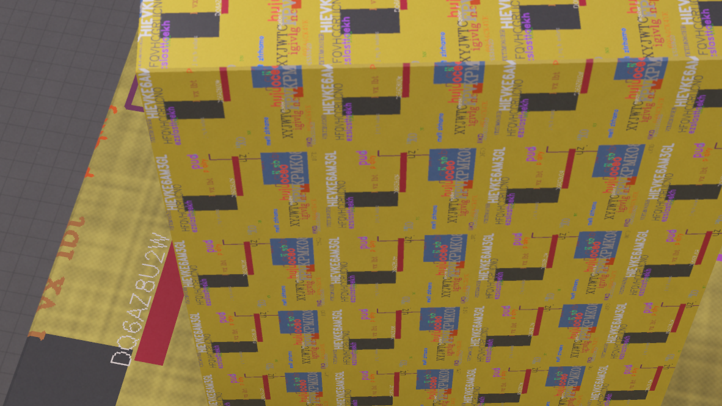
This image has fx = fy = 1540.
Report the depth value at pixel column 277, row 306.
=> 575 millimetres.
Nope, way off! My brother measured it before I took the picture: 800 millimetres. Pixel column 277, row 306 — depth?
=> 800 millimetres.
